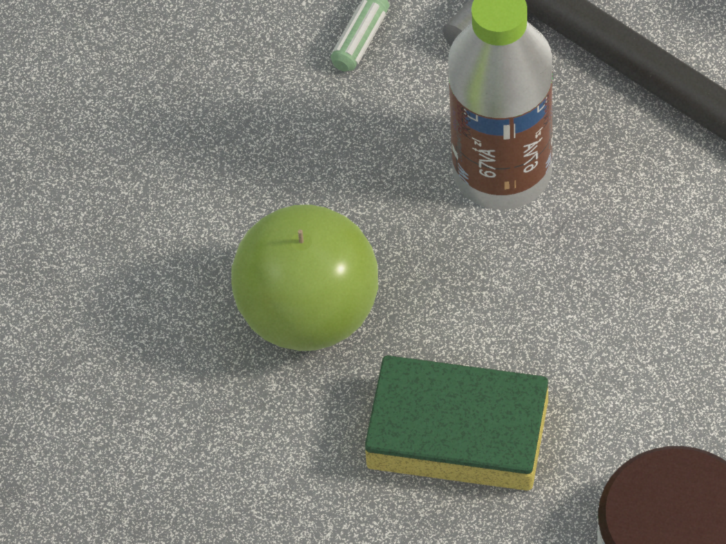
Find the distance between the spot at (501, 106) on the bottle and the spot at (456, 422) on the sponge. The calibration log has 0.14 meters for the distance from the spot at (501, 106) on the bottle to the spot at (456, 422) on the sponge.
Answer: 0.14 meters
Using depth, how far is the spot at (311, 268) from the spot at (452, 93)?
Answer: 0.1 meters
